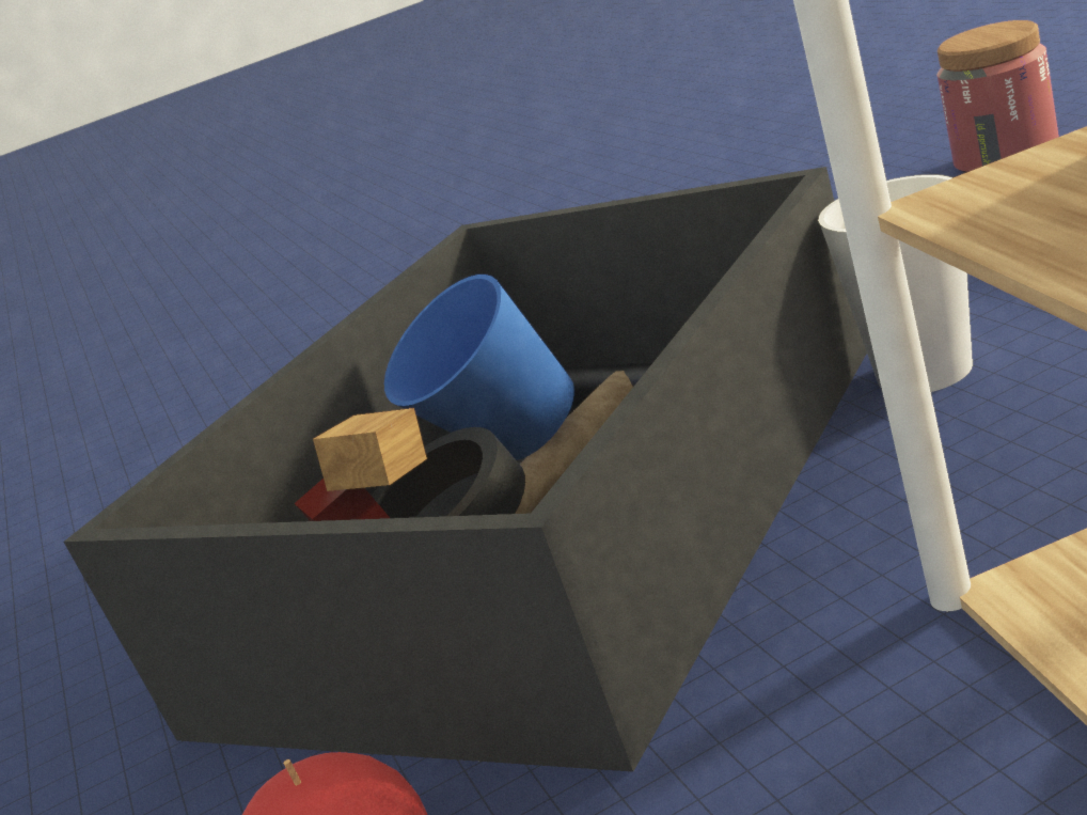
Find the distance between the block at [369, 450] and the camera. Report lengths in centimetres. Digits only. 64.5
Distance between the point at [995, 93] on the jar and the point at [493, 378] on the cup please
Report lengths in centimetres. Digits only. 50.4
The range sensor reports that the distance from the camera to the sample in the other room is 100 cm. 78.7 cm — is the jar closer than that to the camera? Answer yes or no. no
